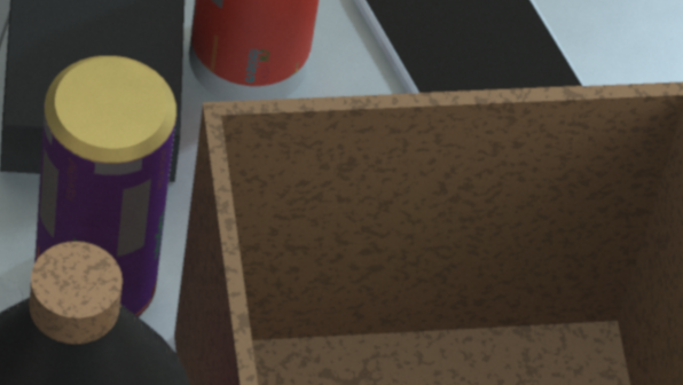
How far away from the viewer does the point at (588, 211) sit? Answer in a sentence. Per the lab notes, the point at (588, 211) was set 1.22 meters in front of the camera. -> Relative to the camera, the point at (588, 211) sits at a depth of 1.22 meters.
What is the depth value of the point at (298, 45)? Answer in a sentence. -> The point at (298, 45) is at a depth of 1.3 meters.
